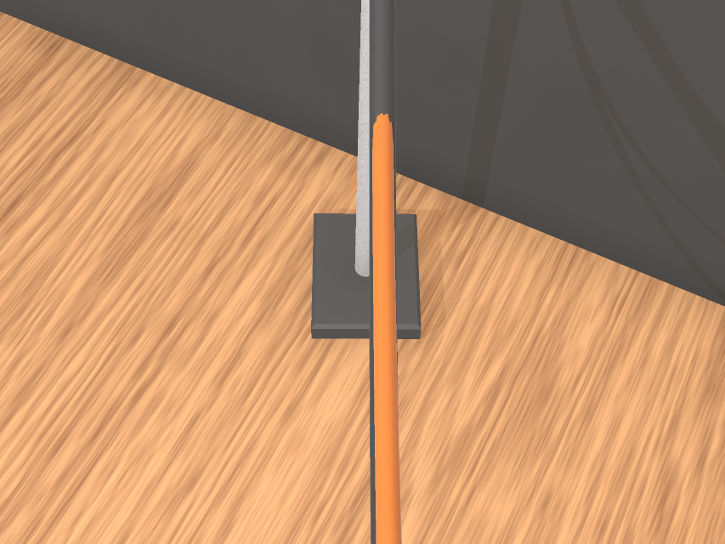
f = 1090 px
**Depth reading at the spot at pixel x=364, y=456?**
I'd say 57.5 cm.

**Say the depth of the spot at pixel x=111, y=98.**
I'd say 70.8 cm.

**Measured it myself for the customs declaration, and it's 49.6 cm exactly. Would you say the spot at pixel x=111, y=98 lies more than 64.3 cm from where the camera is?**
No

